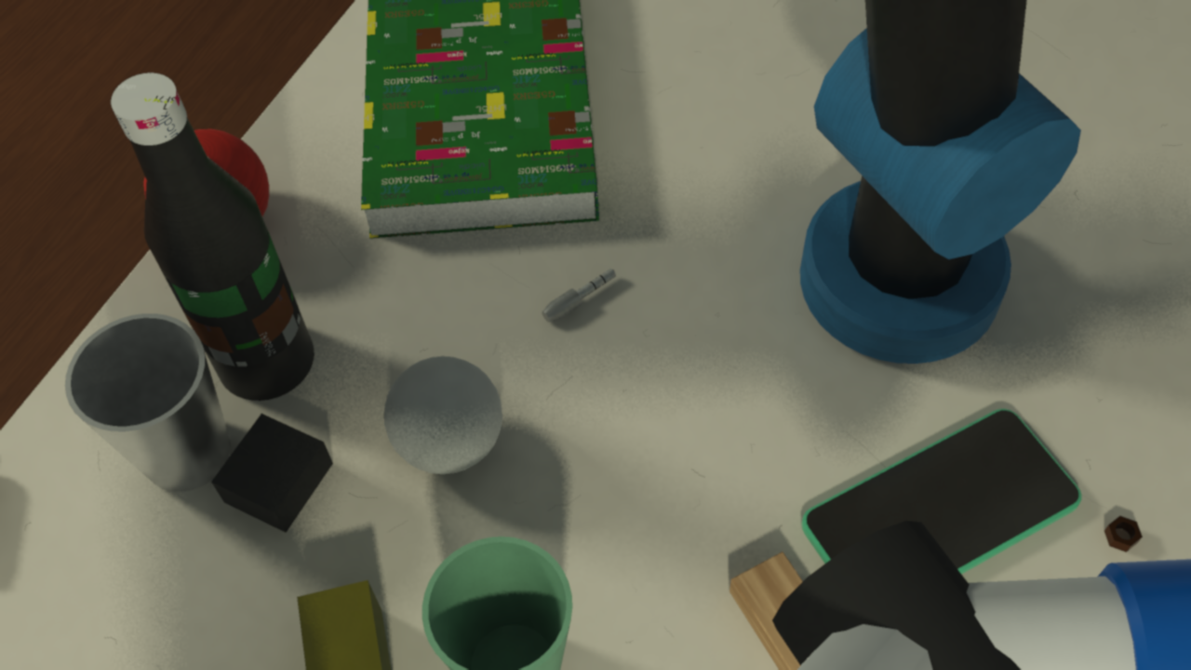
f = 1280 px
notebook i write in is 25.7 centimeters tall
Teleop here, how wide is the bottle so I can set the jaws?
5.9 centimeters.
